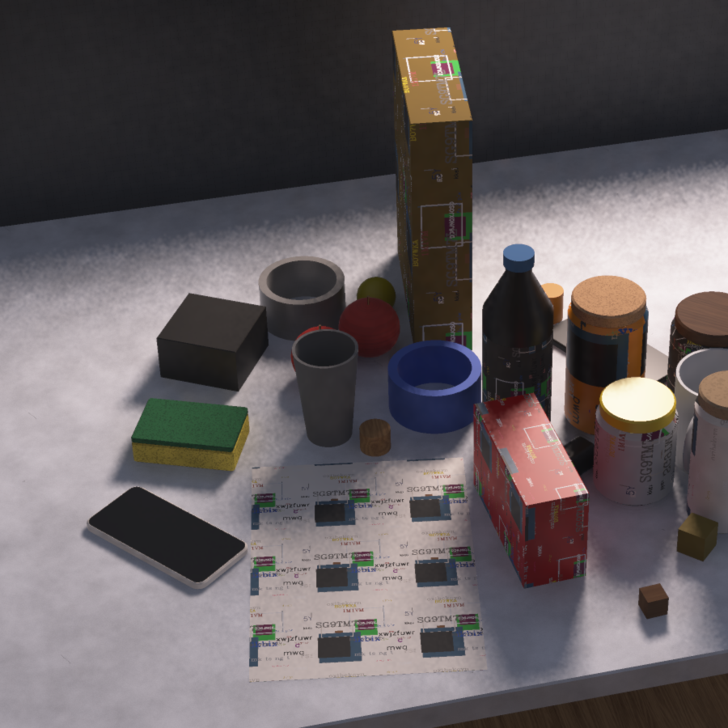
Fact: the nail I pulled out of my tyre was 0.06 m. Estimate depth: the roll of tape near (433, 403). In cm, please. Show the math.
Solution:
Actual size ~ 9.3 cm
Edges: (388, 387), (480, 387)
Apparent size = 480 - 388 = 92 px
Focal length ~ 2080 px
Depth = focal length * actual size / apparent size = 2080 * 9.3 / 92 = 210.3 cm
